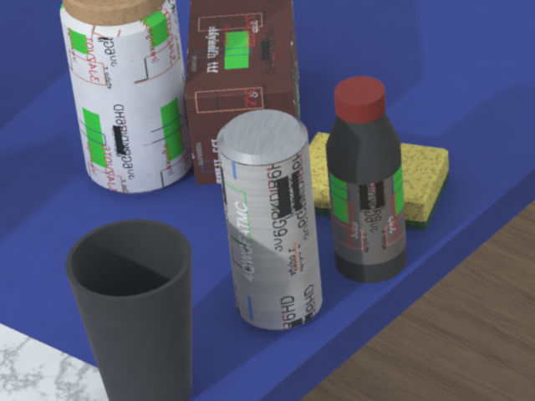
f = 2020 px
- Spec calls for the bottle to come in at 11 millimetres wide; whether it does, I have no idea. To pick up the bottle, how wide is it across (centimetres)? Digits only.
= 4.4
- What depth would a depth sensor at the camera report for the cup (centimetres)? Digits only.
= 112.7
